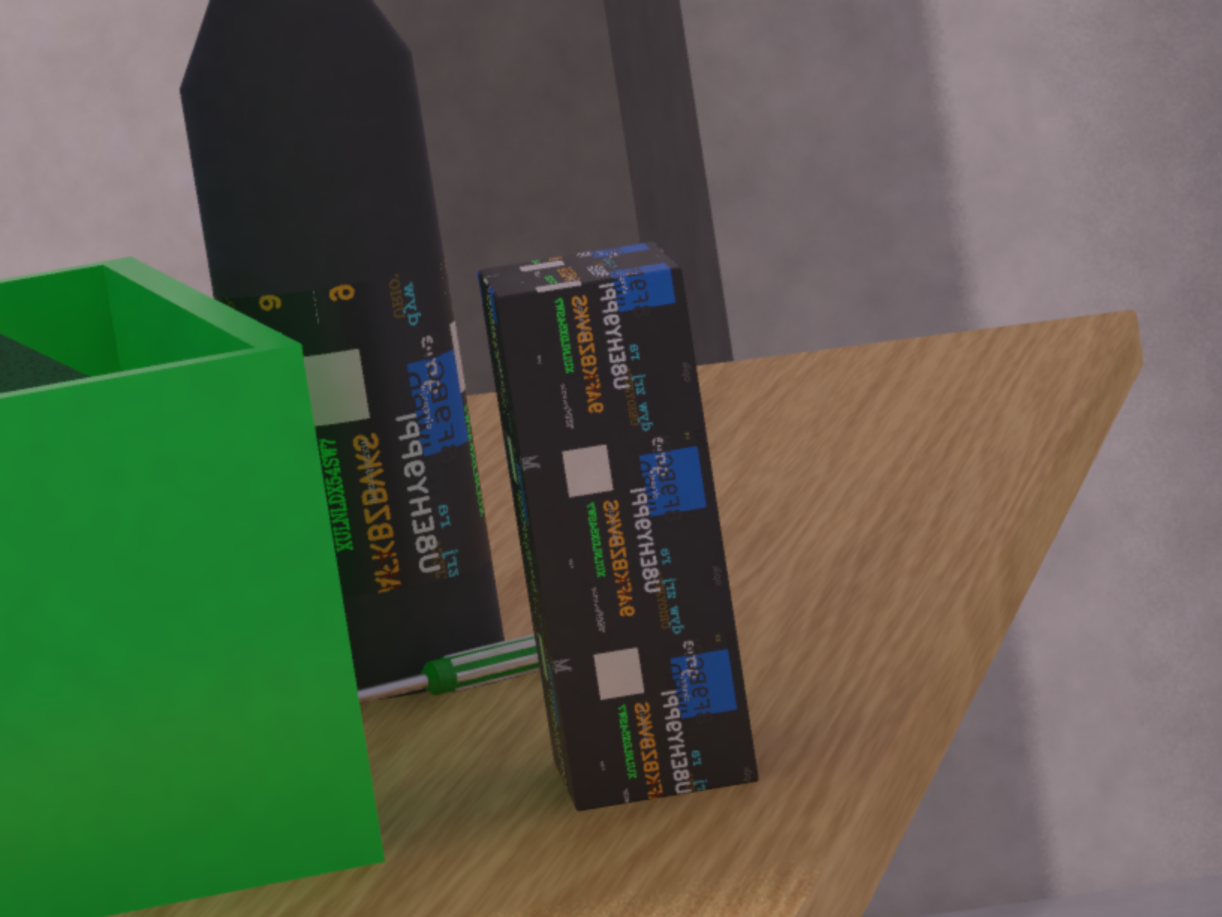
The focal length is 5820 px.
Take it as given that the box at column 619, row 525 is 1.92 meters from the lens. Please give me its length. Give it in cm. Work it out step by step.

Depth ≈ 192.0 cm (given)
Edges: (576, 253), (661, 796)
Span in pixels = sqrt((661 - 576)^2 + (796 - 253)^2) = 550 px
Physical span = depth * span in pixels / focal length = 192.0 * 550 / 5820 = 18.1 cm
